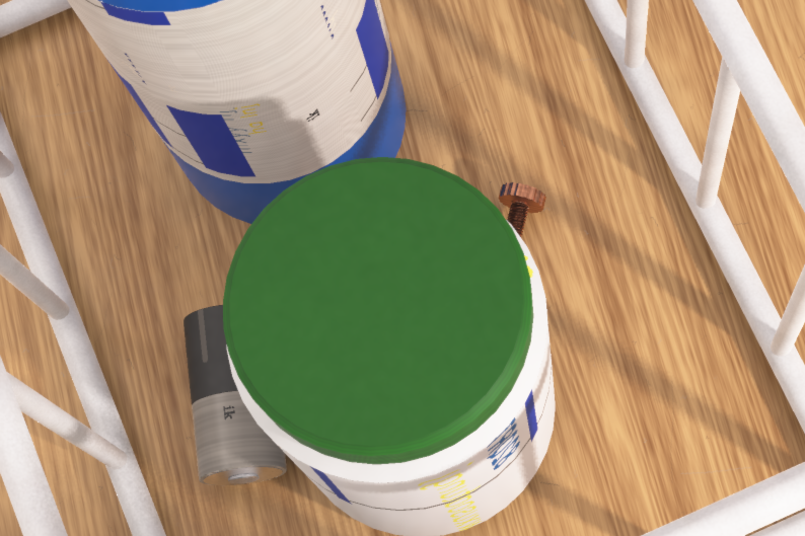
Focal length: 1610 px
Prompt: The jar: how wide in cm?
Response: 7.7 centimetres

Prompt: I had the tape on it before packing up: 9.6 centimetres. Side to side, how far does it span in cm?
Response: 9.6 centimetres

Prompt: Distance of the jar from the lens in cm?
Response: 46.4 centimetres

